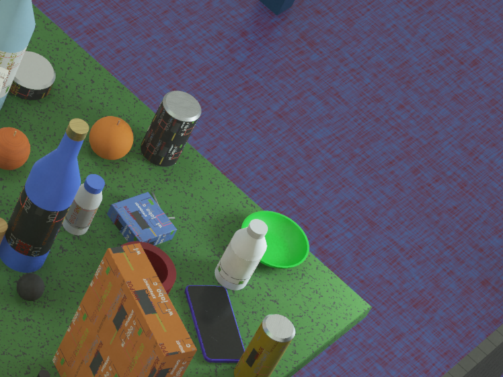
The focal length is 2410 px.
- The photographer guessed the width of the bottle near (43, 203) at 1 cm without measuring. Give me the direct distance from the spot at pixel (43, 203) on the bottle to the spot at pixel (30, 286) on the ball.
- 14 cm
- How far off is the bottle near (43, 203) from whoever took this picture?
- 360 cm
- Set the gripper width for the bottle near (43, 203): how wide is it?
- 7 cm
